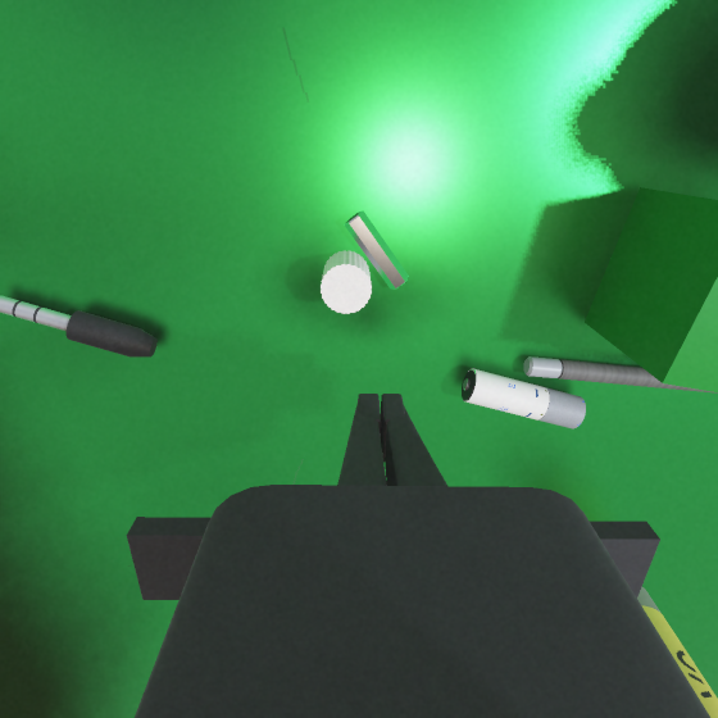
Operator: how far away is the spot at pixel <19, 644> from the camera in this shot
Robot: around 10.6 in
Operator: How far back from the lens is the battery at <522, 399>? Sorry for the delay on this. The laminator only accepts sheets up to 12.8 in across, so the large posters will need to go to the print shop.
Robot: around 7.5 in
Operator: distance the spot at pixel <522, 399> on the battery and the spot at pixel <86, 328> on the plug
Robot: around 6.8 in
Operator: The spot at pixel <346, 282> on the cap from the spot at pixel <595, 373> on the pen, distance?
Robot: around 4.4 in
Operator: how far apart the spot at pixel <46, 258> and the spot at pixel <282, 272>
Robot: around 3.5 in
